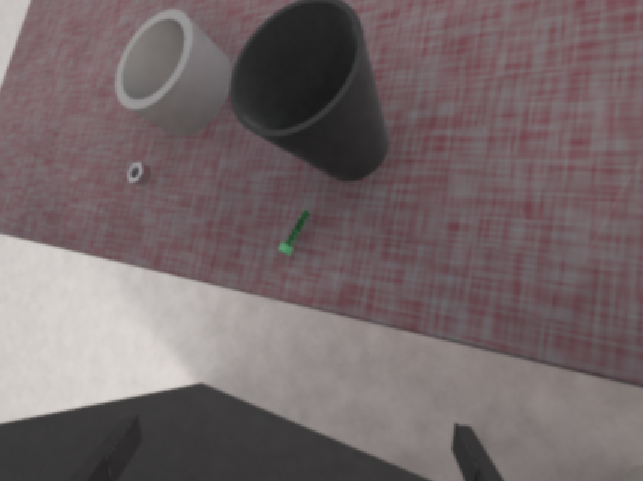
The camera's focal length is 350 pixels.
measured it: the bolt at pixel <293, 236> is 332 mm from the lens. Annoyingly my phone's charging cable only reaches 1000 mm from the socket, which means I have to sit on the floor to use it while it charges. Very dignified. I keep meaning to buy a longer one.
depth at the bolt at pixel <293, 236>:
332 mm.
